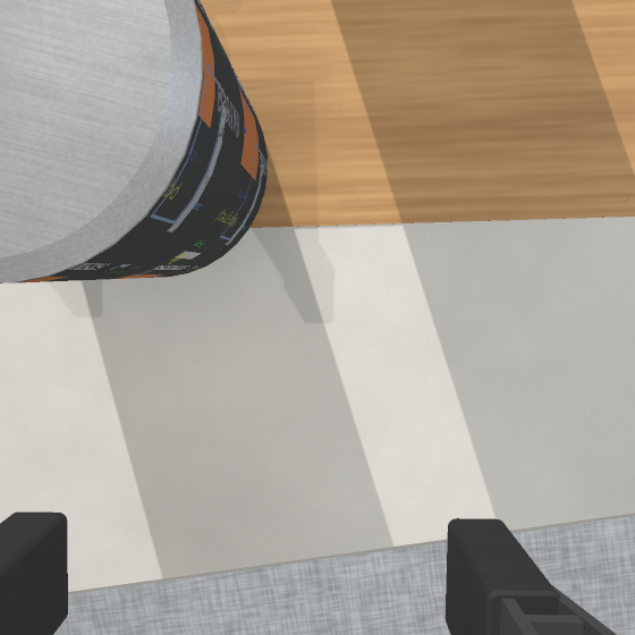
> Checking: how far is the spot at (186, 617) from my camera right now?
roughly 93.4 cm
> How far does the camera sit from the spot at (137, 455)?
roughly 21.5 cm
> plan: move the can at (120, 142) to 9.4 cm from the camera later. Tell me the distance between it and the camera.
roughly 9.8 cm
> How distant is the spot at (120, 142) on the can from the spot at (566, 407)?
roughly 17.3 cm
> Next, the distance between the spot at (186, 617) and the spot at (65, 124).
roughly 98.3 cm
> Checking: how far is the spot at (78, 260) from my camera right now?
roughly 10.3 cm
